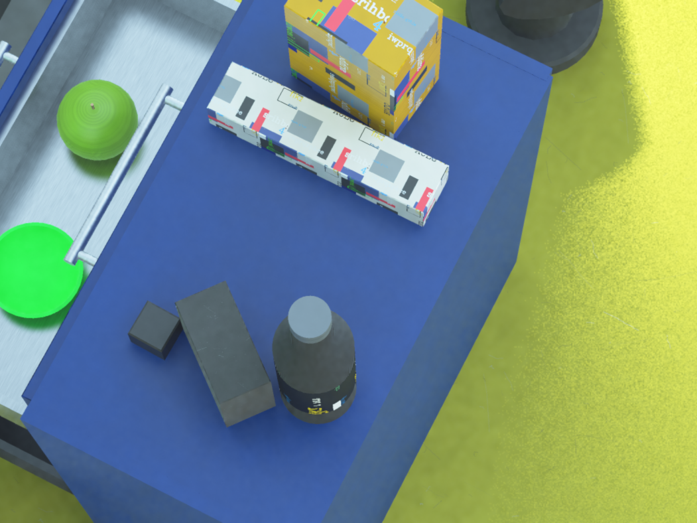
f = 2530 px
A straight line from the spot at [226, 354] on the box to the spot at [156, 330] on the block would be 9 cm long.
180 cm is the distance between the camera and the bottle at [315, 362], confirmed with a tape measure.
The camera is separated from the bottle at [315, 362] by 180 cm.
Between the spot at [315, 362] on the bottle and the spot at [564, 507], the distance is 79 cm.
